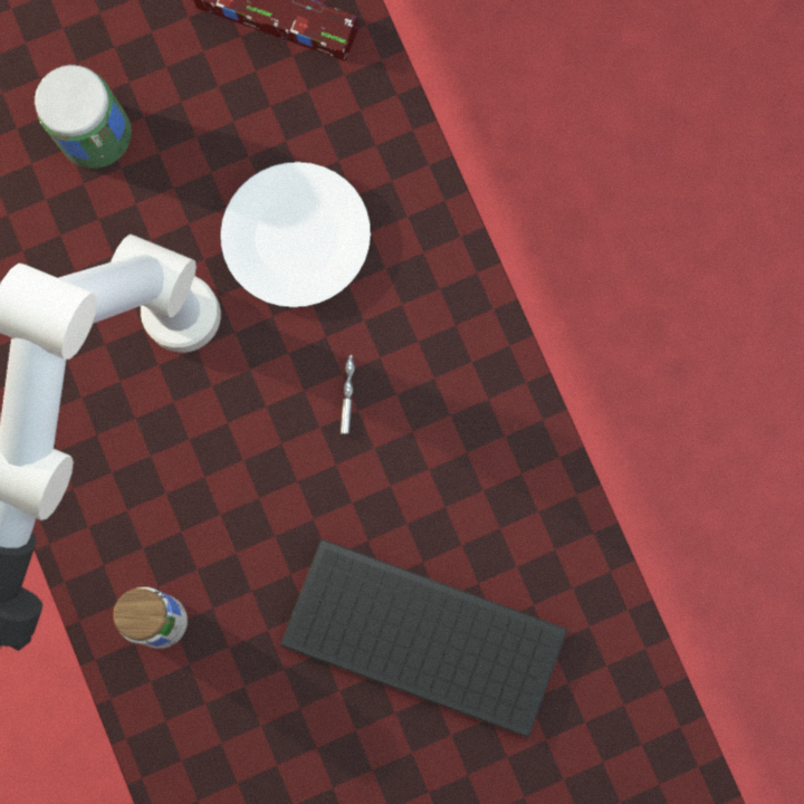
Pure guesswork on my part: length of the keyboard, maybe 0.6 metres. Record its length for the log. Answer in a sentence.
The span of the keyboard along its longest direction is 0.3 metres.
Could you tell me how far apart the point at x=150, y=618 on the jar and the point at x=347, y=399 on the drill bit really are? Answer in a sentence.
A straight line from the point at x=150, y=618 on the jar to the point at x=347, y=399 on the drill bit would be 0.3 metres long.
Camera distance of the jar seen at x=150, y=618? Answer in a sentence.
Along the camera's viewing axis, the jar seen at x=150, y=618 is 2 metres out.
